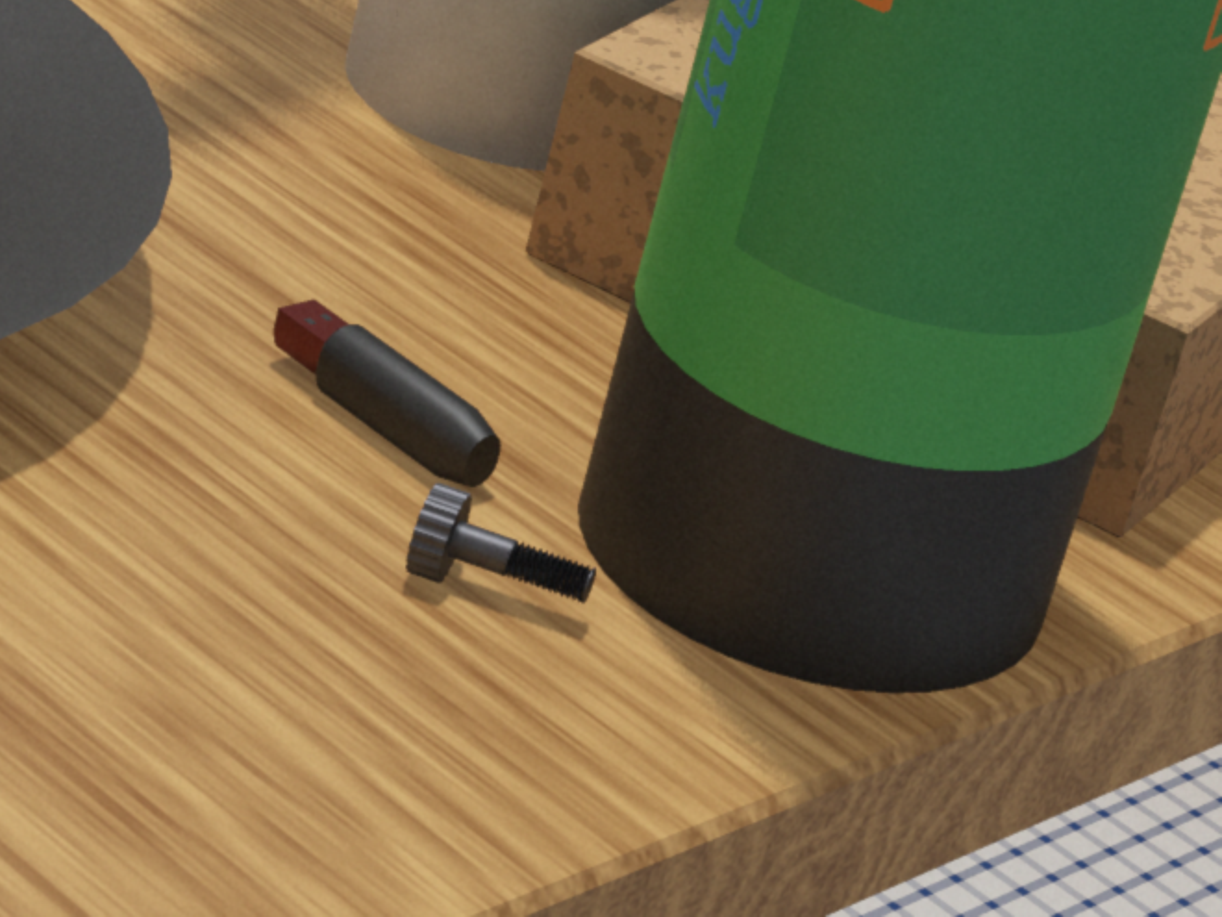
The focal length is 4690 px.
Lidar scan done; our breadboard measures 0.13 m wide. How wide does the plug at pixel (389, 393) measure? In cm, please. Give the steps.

Distance from the camera ≈ 74.3 cm
Edge pixels: (362, 422), (408, 359)
Apparent span = √((408 - 362)² + (422 - 359)²) = 78 px
True span = distance from the camera · apparent span / focal length = 74.3 · 78 / 4690 = 1.2 cm
